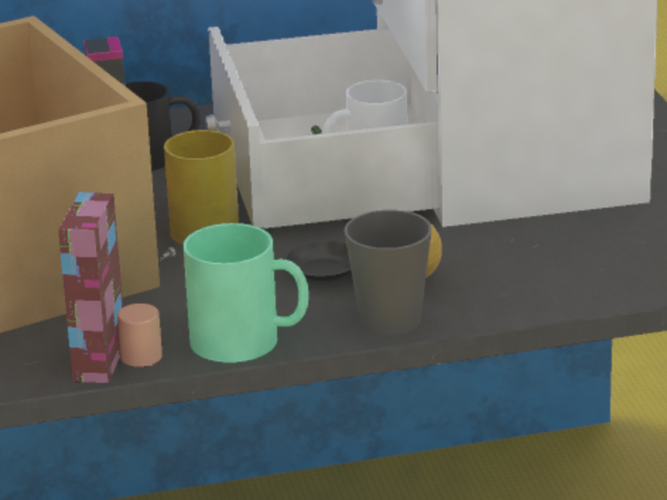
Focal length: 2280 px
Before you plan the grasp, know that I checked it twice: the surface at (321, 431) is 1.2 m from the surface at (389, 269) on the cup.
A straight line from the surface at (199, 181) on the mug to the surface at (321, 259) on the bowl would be 0.2 m long.
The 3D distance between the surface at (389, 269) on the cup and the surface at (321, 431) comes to 1.2 m.
